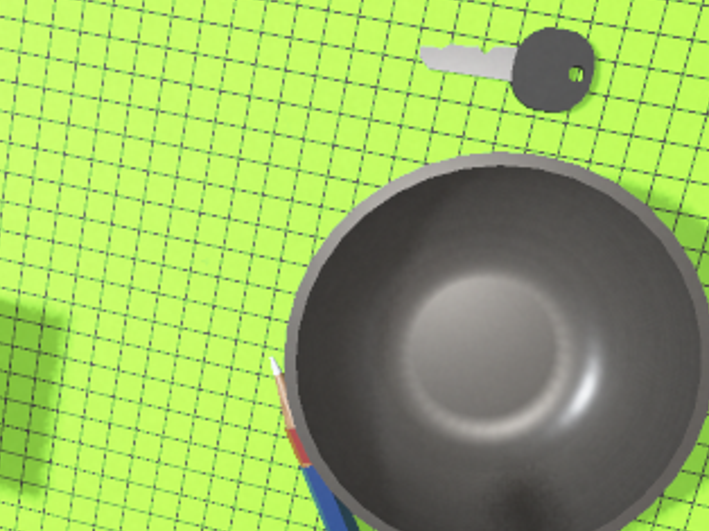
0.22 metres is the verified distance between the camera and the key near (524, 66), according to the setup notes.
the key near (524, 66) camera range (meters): 0.22
